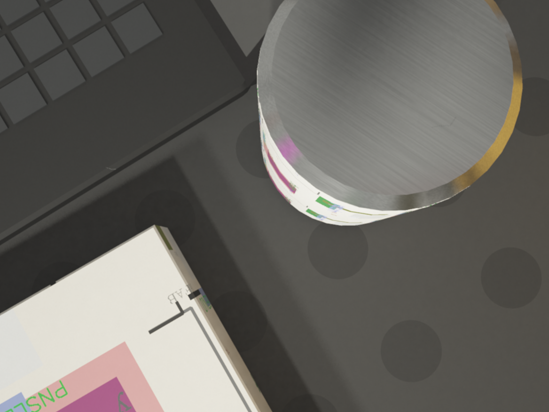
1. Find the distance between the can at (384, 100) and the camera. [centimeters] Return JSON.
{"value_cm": 17.8}
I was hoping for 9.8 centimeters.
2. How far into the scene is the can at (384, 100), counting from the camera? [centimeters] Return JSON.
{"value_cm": 17.8}
